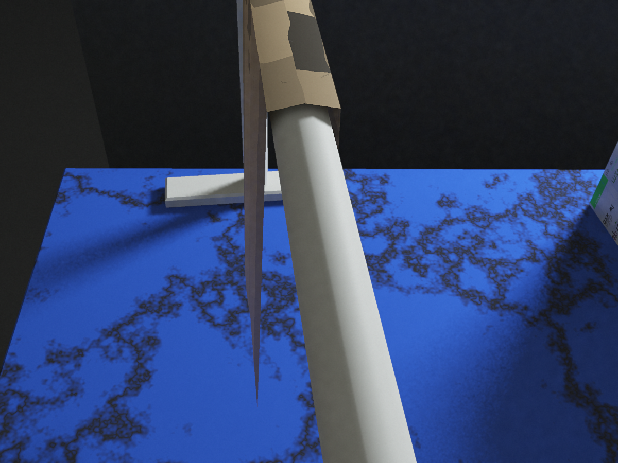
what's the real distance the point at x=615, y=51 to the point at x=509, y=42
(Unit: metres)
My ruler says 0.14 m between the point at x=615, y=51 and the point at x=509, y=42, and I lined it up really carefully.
The answer is 0.14 m.
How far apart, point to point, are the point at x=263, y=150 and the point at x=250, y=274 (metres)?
Straight line: 0.17 m.
